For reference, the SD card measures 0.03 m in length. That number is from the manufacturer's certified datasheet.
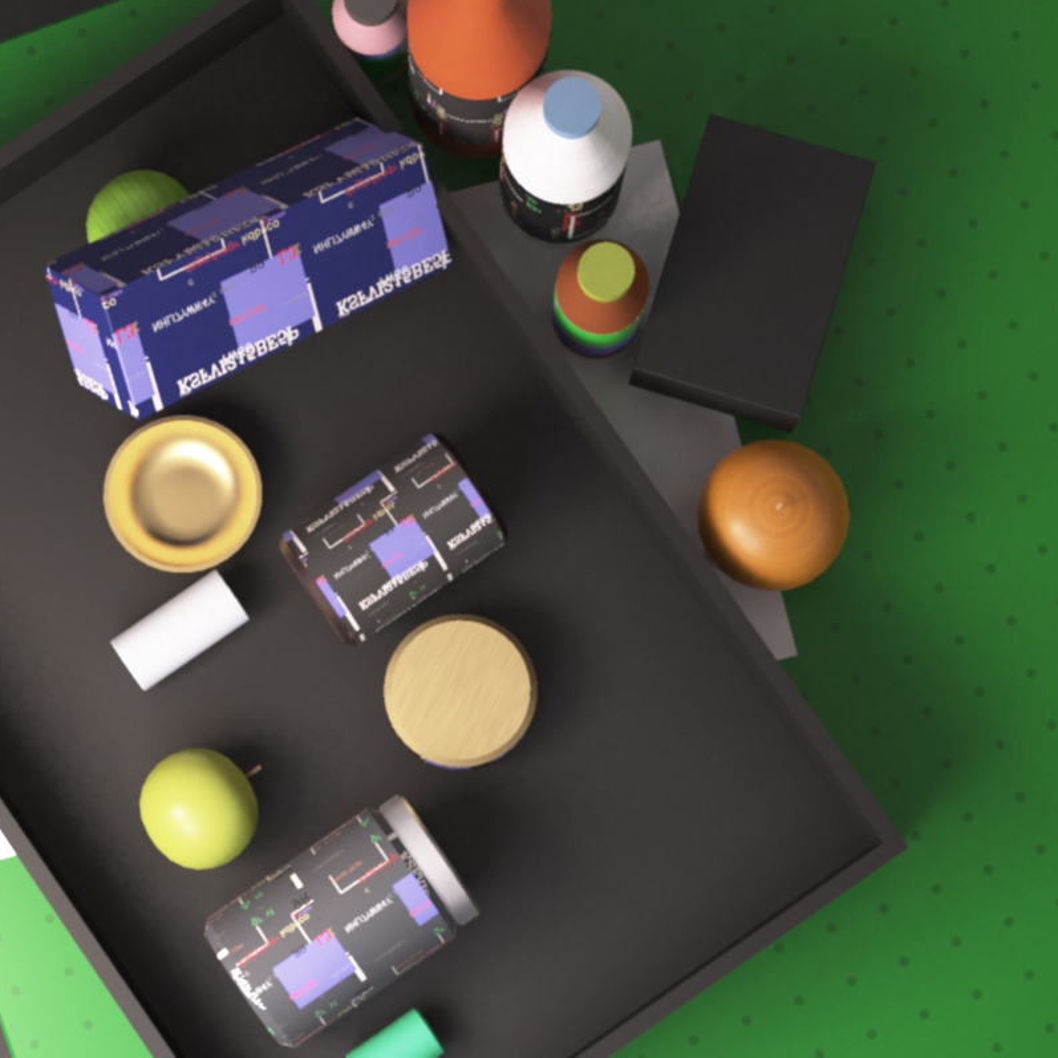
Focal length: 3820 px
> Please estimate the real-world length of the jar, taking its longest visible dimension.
0.13 m
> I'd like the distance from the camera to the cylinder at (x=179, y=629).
2.12 m
